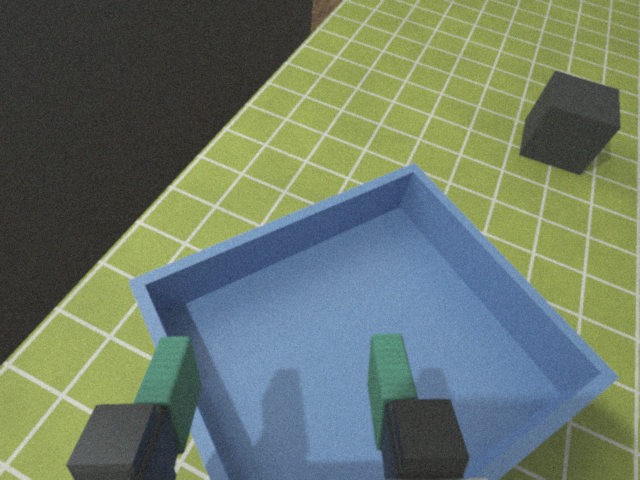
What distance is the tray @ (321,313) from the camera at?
Around 231 millimeters

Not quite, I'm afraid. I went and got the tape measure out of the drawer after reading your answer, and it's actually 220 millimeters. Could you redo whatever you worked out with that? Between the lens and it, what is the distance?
220 millimeters

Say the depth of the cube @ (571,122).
Around 276 millimeters

